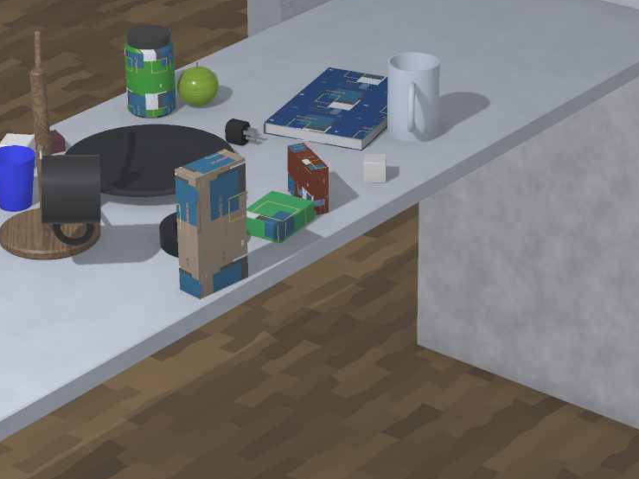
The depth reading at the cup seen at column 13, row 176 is 2.94 meters.
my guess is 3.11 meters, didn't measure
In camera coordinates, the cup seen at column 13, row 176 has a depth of 2.94 meters.
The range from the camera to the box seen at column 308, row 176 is 2.93 meters.
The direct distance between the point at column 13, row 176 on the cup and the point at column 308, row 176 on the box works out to 0.41 meters.
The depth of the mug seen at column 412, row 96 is 3.11 meters.
